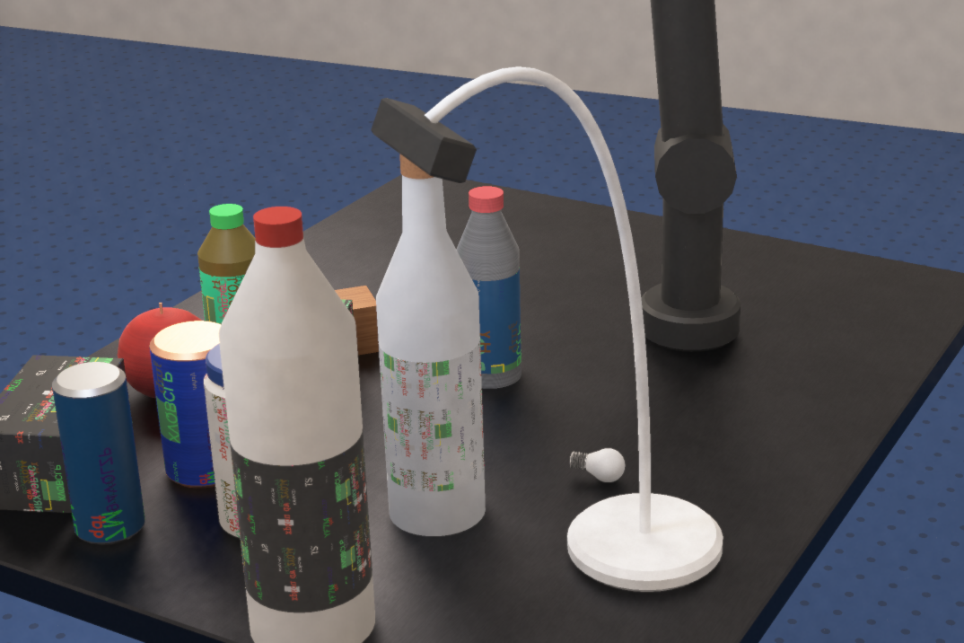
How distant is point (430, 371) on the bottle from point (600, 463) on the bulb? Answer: 0.19 m
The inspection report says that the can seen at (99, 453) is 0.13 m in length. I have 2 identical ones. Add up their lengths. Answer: 0.26 m
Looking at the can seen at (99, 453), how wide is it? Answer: 0.05 m
